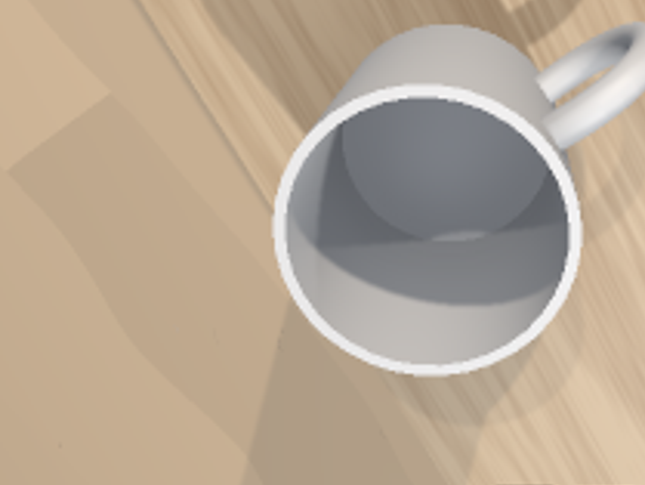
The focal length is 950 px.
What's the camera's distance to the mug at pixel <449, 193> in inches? 12.8 in
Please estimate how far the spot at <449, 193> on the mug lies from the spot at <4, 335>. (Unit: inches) 7.1 in
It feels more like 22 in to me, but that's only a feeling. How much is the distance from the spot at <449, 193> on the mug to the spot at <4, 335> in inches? 7.1 in
